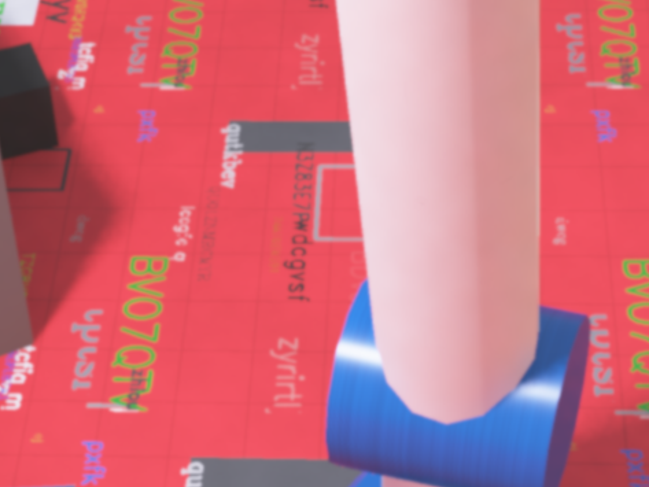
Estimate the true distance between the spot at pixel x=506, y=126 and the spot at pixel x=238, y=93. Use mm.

about 444 millimetres

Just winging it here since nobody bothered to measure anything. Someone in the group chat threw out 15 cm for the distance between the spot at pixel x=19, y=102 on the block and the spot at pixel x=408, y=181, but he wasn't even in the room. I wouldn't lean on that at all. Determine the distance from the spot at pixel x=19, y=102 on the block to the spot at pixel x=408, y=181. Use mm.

about 407 millimetres

